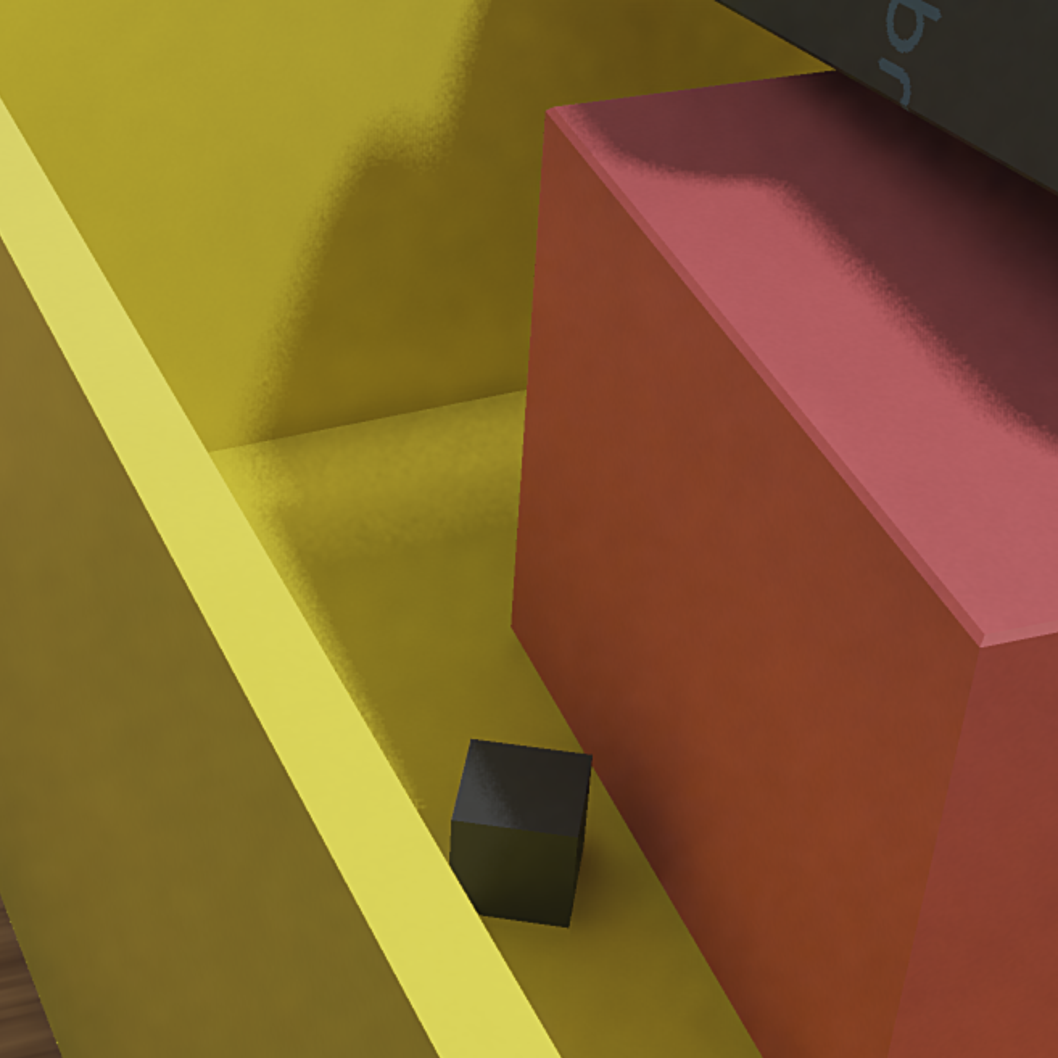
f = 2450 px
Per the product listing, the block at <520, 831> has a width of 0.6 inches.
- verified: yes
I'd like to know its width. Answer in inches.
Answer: 0.6 inches
